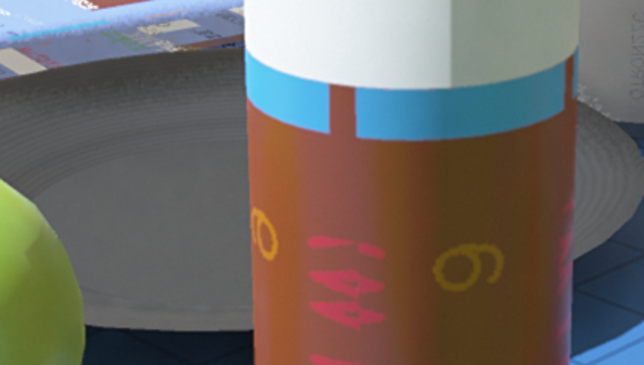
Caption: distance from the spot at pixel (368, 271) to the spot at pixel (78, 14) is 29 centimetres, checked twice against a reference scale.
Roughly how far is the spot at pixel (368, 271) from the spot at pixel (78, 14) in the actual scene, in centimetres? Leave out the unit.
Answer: 29
